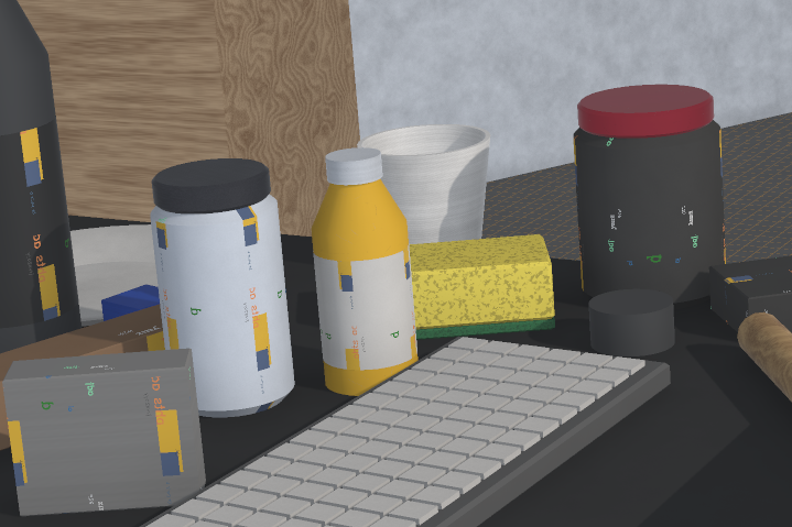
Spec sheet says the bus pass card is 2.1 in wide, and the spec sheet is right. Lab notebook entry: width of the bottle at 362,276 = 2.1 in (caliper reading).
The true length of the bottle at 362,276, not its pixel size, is 5.3 in.
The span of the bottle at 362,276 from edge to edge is 2.1 in.
